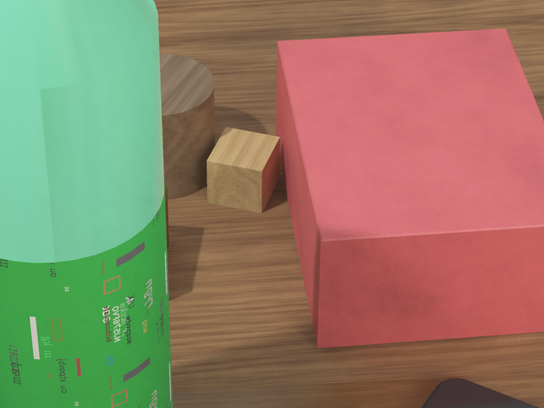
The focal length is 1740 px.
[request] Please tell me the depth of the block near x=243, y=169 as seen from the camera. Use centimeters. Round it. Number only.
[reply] 91
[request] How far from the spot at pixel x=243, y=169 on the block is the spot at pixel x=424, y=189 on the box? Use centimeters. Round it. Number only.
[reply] 12
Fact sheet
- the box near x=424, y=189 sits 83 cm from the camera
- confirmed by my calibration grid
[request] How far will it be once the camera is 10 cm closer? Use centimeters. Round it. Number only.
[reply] 73
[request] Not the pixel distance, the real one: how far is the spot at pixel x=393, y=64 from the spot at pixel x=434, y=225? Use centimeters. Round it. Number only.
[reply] 14
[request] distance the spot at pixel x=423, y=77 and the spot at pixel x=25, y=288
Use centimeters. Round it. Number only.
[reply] 32
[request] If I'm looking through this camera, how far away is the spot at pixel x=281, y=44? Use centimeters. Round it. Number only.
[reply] 93
